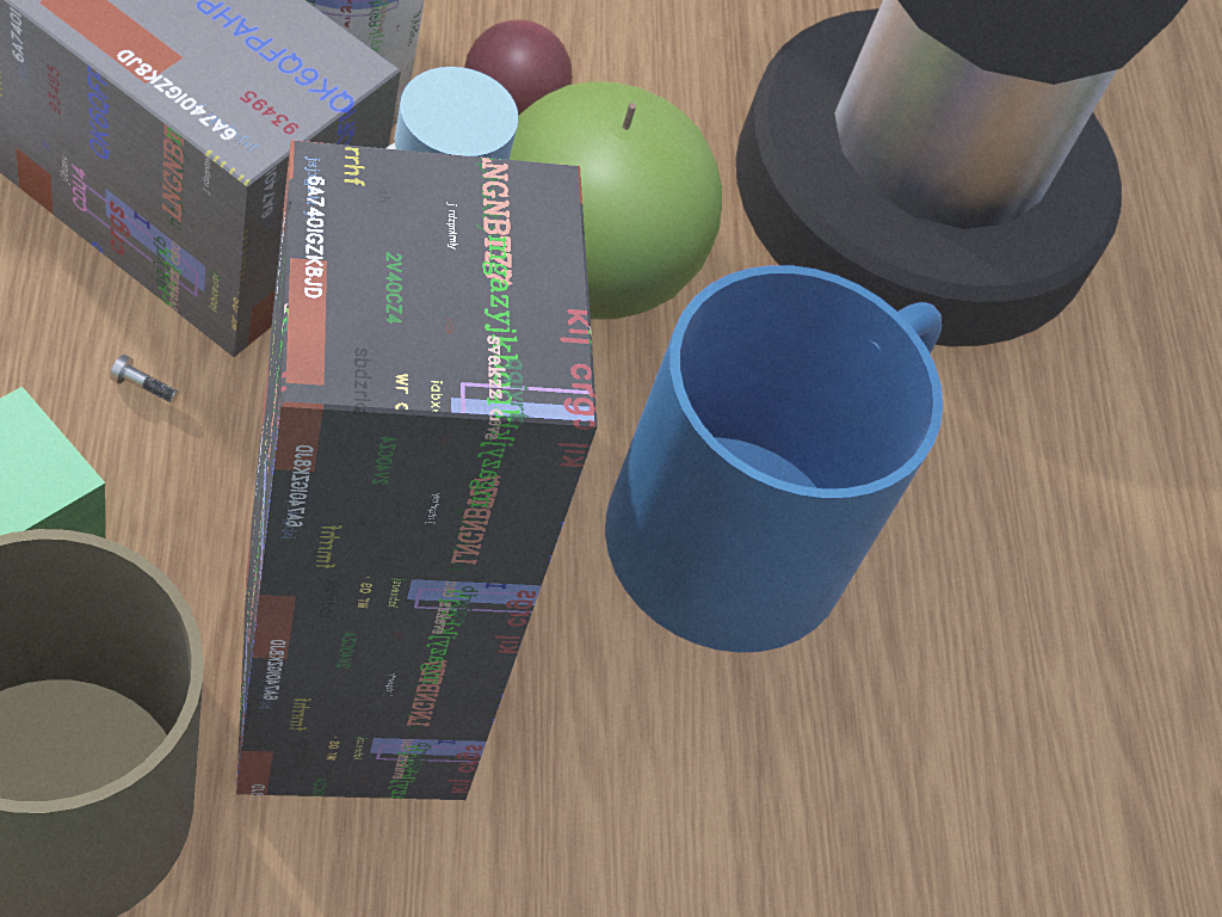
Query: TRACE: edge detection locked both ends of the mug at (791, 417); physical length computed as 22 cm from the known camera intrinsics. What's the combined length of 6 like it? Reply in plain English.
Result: It works out to 132 cm.
